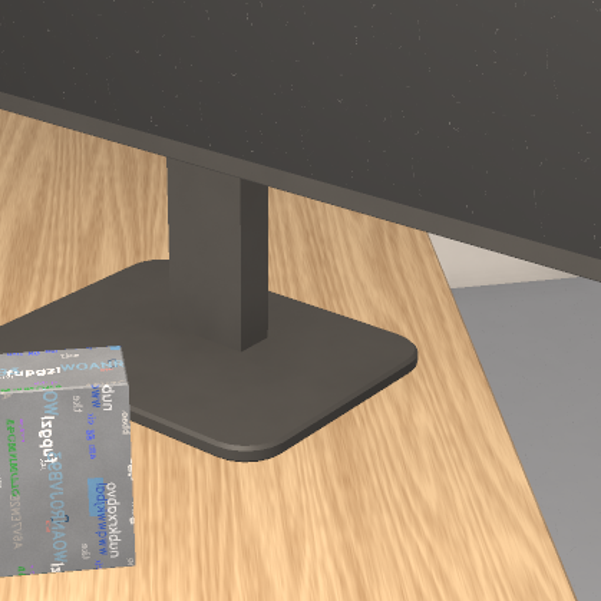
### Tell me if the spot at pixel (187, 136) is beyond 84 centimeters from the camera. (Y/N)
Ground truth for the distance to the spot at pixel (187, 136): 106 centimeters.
Y

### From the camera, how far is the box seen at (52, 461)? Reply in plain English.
The camera sees the box seen at (52, 461) at a depth of 86 centimeters.

